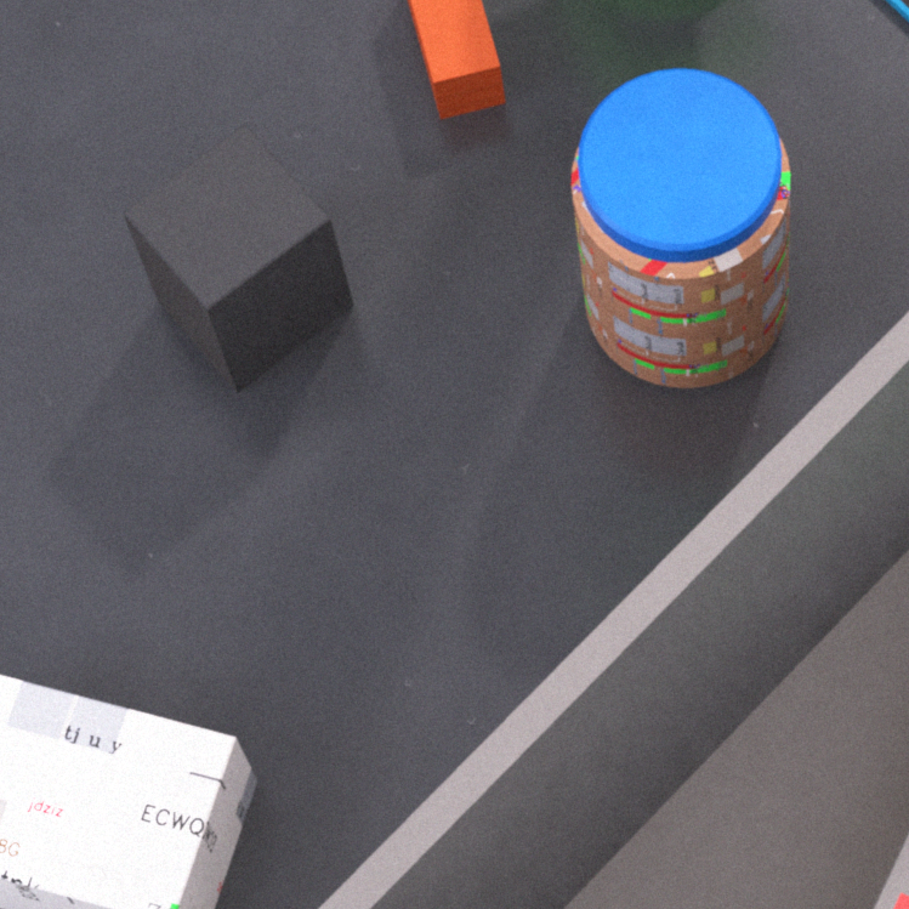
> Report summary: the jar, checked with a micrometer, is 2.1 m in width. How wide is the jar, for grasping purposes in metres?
About 0.08 m, going by the photo. Is 2.1 m a typo?
